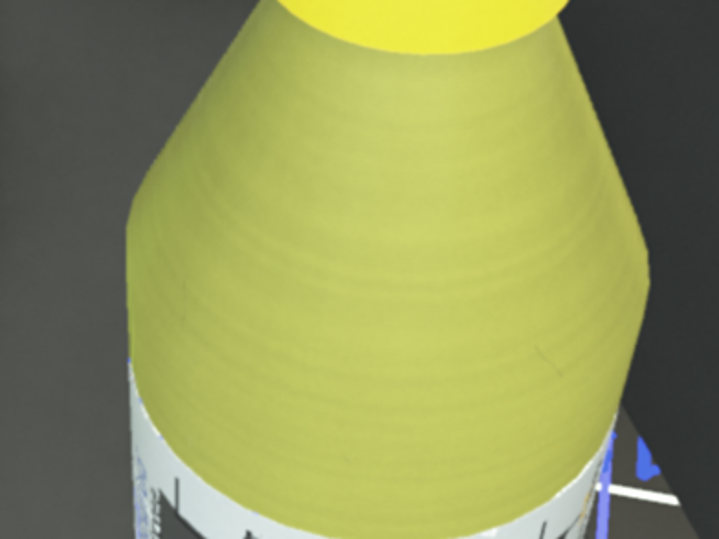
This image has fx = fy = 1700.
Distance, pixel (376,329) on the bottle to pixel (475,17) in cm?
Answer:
Approximately 3.3 cm
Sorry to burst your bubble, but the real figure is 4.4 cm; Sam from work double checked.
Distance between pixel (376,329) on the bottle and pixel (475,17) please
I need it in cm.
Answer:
4.4 cm
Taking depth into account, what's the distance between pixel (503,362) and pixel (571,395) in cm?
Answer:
Approximately 1.3 cm
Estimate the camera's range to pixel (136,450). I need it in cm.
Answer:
Approximately 27.1 cm
